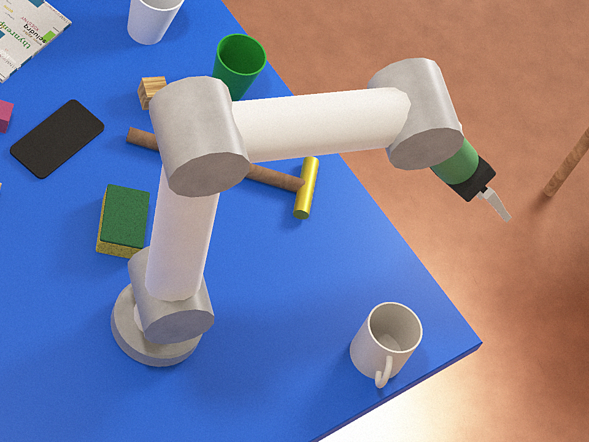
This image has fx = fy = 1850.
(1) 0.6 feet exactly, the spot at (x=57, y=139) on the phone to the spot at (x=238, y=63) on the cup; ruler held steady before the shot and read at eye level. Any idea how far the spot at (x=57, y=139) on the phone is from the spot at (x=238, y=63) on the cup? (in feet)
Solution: 0.6 feet
